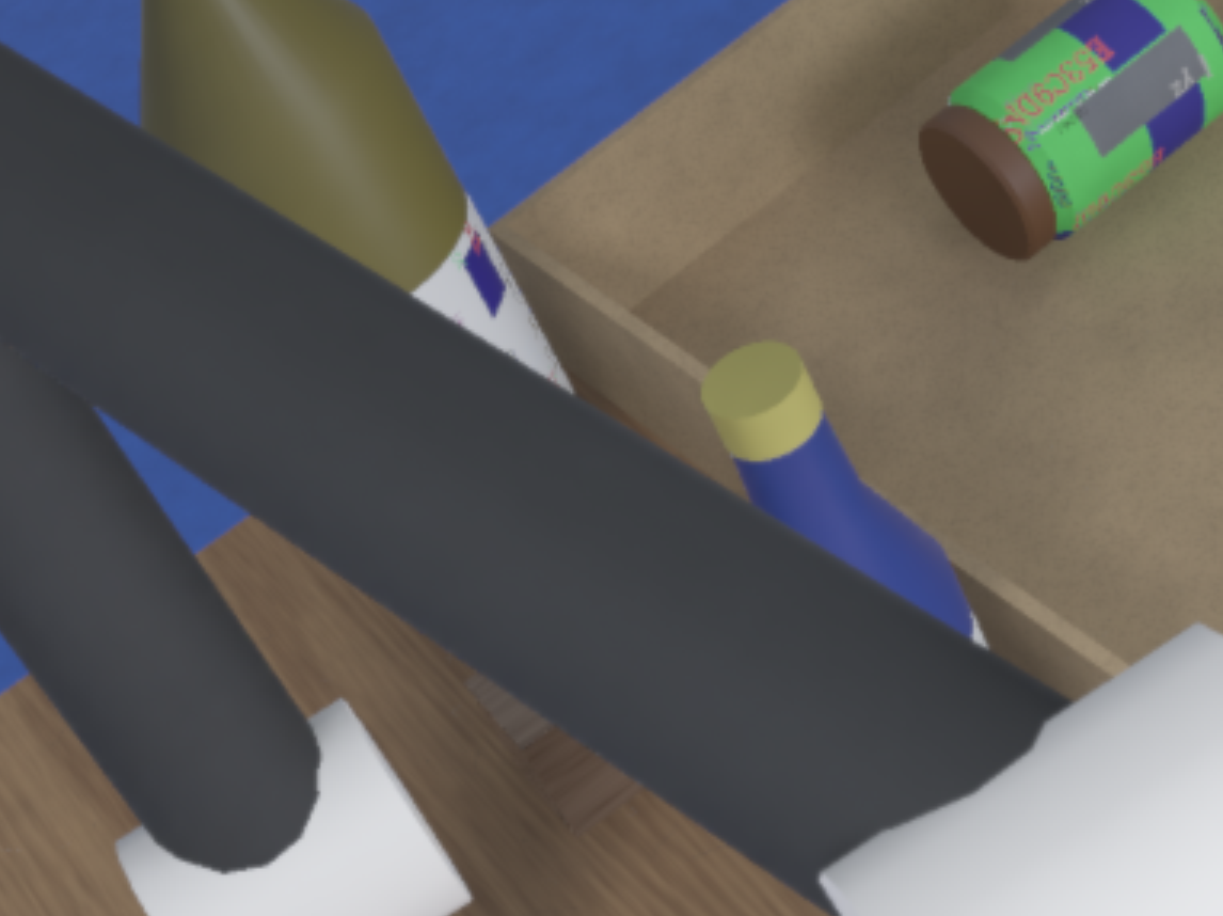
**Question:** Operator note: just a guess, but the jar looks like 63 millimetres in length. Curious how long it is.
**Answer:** approximately 126 millimetres

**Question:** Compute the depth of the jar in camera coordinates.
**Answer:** approximately 1147 millimetres

